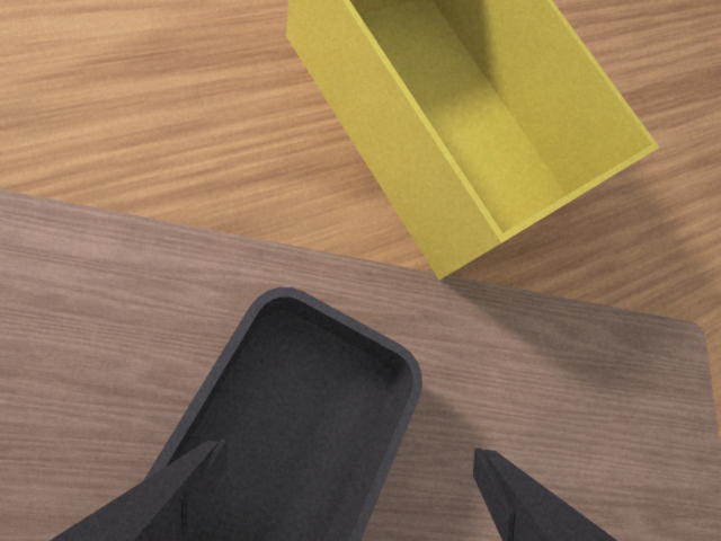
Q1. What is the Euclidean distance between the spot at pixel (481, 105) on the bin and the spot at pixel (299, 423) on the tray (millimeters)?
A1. 271 mm

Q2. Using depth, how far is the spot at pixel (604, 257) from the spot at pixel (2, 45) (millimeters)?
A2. 436 mm

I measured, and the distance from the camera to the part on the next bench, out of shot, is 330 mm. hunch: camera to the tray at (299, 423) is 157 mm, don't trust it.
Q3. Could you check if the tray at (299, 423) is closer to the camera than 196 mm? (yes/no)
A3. No

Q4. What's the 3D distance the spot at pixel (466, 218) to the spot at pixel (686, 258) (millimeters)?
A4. 242 mm

